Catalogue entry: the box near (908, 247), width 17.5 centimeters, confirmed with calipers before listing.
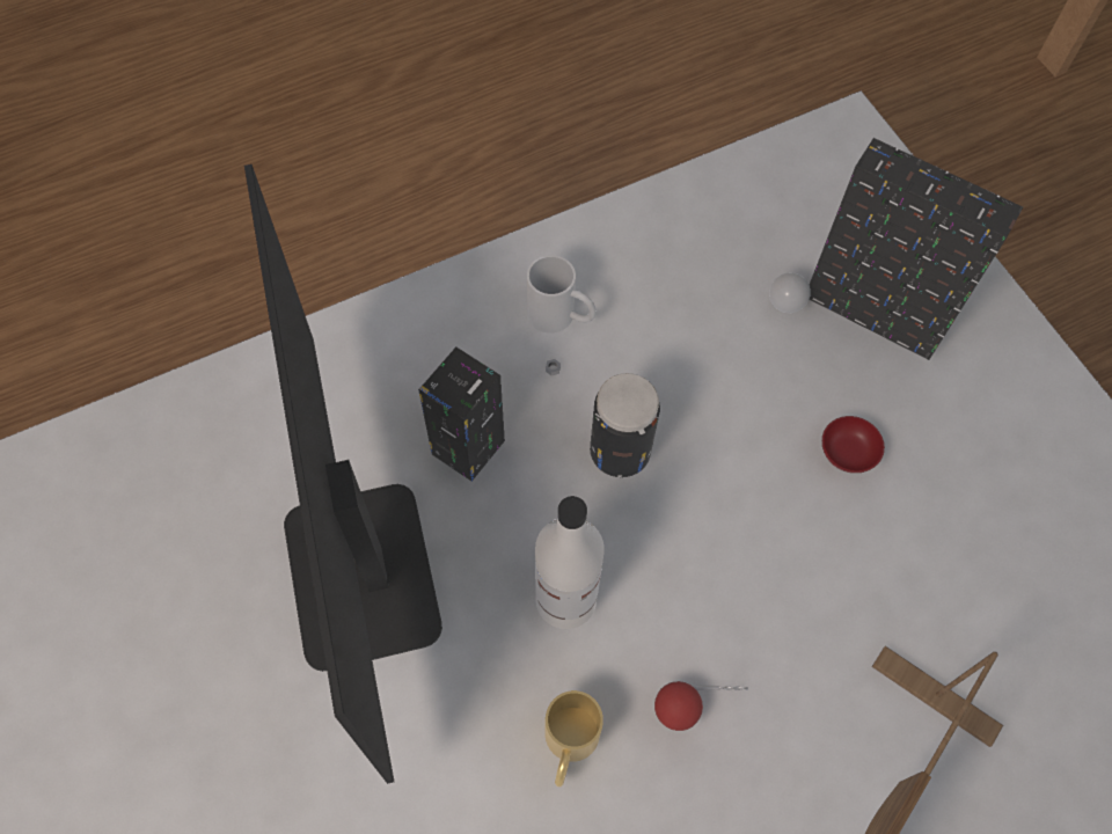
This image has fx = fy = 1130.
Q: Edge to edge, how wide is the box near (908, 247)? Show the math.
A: Actual span = 17.5 cm (as stated)
Answer: 17.5 cm
